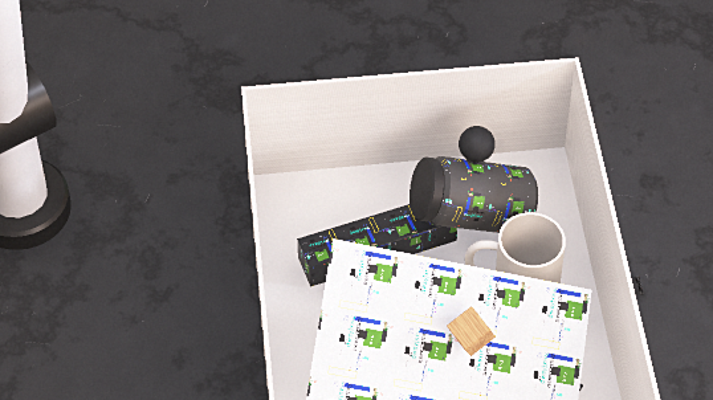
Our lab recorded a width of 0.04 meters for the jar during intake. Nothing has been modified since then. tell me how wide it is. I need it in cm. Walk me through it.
Physical size = 4.0 cm (your figure)
There's nothing to calculate: the width is 4.0 cm.
